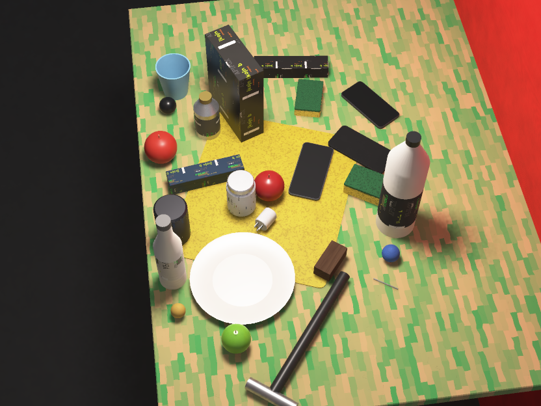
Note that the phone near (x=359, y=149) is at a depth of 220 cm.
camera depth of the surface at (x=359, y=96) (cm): 230
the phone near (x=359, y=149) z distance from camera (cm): 220
